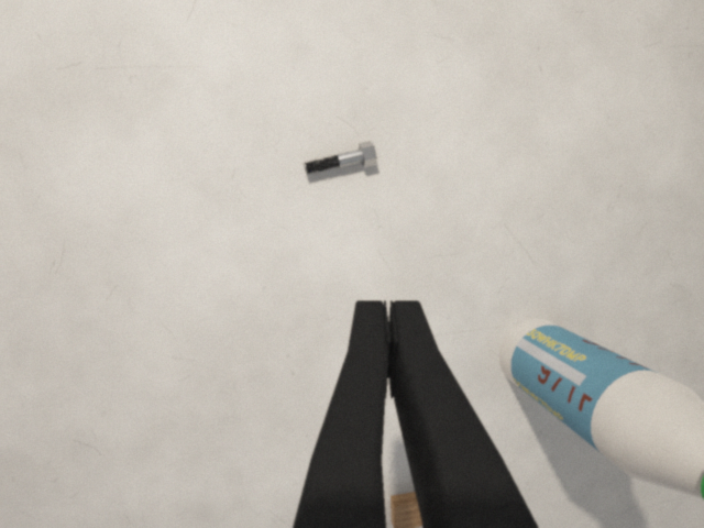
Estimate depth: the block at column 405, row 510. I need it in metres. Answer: 0.287 meters
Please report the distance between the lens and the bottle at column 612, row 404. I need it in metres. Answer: 0.199 meters
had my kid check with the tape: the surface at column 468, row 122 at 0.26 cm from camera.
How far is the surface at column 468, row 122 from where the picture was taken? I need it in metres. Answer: That 0.26 cm doesn't fit this picture. I'd estimate 0.26 meters.
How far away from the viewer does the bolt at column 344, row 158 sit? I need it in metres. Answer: 0.24 meters
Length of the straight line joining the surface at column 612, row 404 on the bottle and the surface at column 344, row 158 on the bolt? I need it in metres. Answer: 0.187 meters
